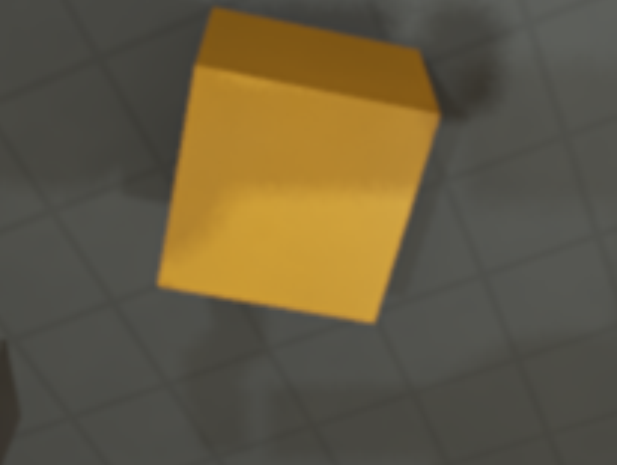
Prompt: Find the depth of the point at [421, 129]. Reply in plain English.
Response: The point at [421, 129] has a depth from the camera of 17.6 cm.

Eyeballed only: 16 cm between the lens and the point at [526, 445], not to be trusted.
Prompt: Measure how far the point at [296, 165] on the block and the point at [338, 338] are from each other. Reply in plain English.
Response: The distance from the point at [296, 165] on the block to the point at [338, 338] is 8.6 cm.

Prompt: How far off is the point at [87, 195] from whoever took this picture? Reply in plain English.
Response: The point at [87, 195] is at a depth of 22.7 cm.

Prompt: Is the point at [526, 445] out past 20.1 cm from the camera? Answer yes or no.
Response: Yes

